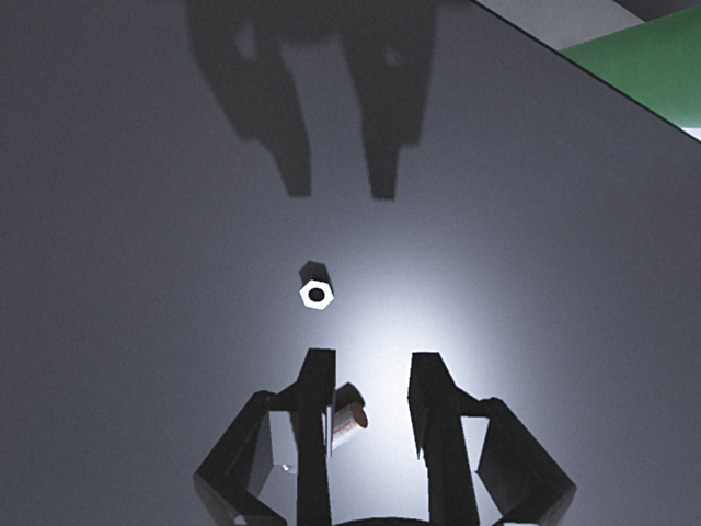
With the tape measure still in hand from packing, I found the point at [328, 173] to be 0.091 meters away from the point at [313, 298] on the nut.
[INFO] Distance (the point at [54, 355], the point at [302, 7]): 0.326 meters
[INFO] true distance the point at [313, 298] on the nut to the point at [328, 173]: 0.091 meters
